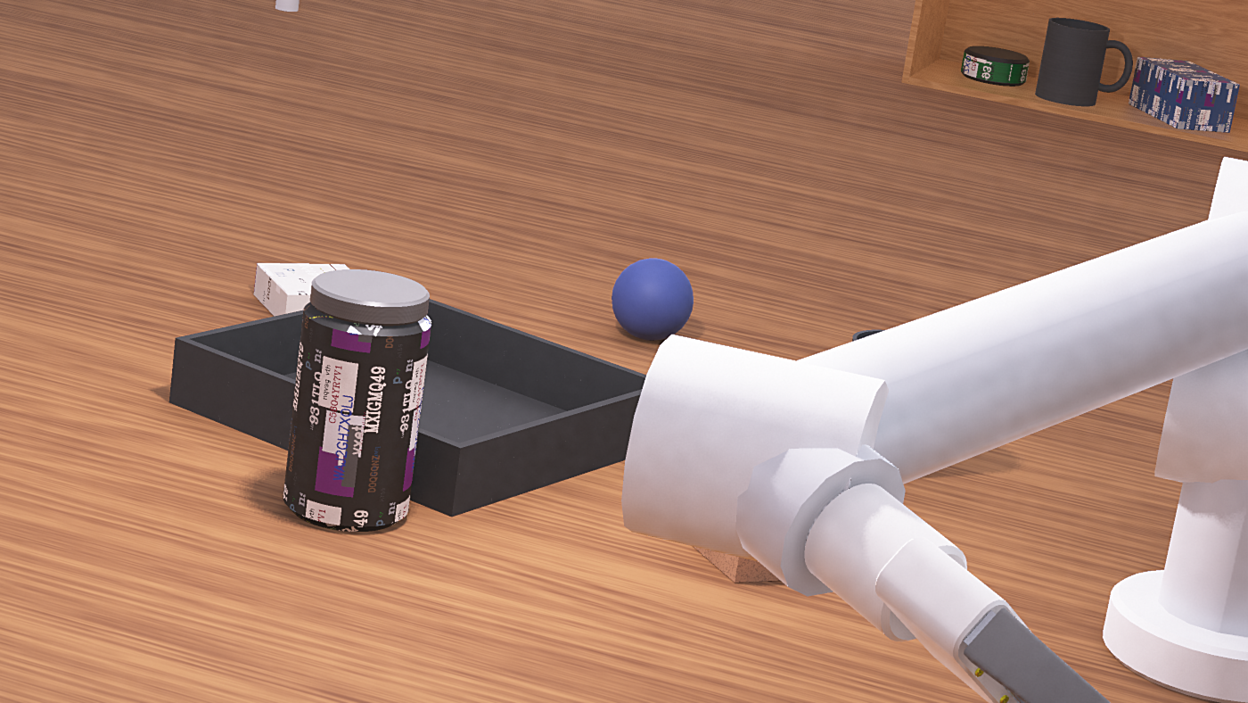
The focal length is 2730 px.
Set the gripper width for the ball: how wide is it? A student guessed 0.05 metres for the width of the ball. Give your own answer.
0.07 metres
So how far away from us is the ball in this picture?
2.19 metres
